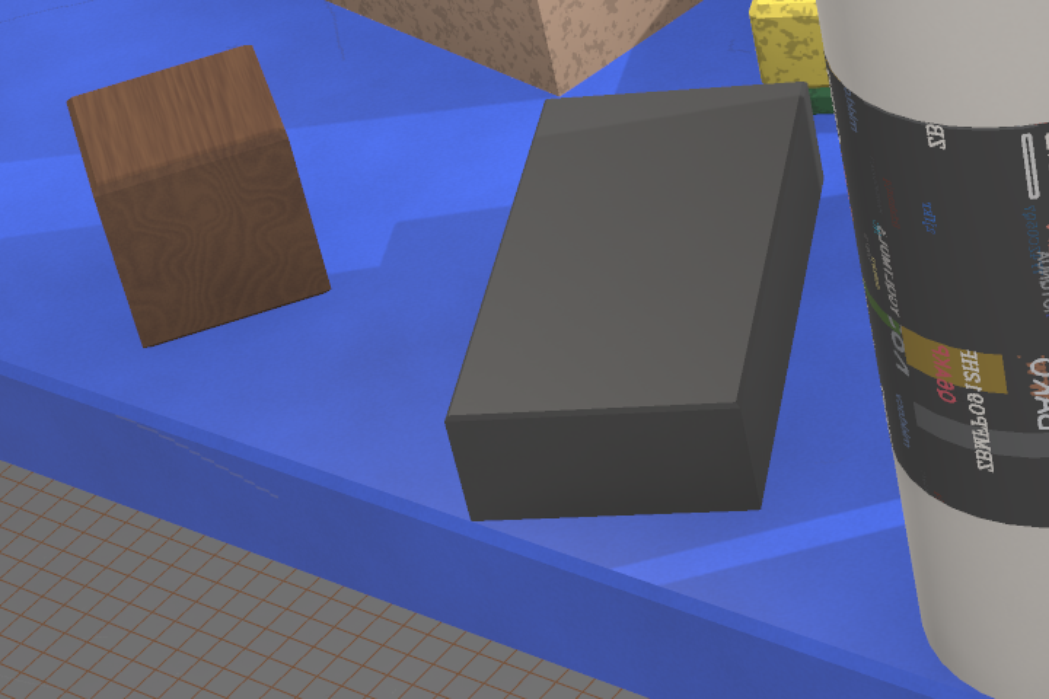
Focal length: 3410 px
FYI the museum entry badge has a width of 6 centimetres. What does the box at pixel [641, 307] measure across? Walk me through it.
Distance ≈ 64.1 cm
Endpoints: (492, 273), (794, 331)
Span in pixels = √((794 − 492)² + (331 − 273)²) = 308 px
Actual span = distance × span in pixels / focal length = 64.1 × 308 / 3410 = 5.8 cm
